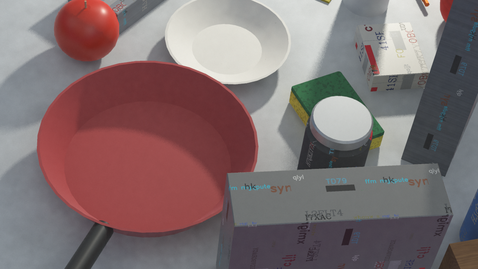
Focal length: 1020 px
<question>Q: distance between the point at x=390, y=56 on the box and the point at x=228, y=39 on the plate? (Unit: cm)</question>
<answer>20.2cm</answer>
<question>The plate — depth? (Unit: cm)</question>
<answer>127.9cm</answer>
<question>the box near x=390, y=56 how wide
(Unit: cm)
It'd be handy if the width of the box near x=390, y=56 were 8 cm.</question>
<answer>7.7cm</answer>
